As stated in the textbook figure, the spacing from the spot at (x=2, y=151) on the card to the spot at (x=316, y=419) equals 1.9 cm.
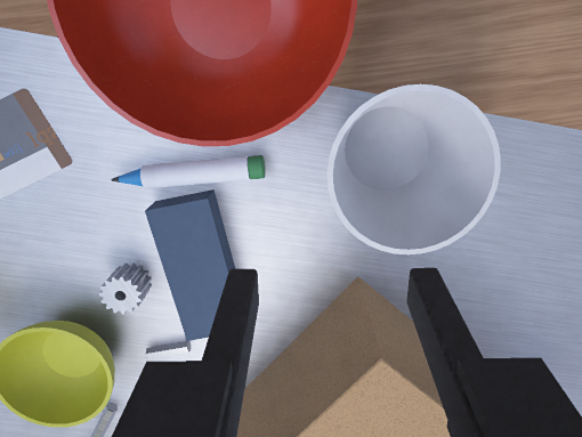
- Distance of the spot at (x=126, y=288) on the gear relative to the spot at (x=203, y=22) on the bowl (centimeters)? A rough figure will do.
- 18 cm
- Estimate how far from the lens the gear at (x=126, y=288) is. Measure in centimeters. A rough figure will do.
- 30 cm
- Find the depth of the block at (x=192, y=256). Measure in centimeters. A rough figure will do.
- 29 cm
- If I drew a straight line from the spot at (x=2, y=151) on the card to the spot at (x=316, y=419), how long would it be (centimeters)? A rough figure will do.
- I think there's been a mix-up: it looks like 26 cm, not 1.9 cm.
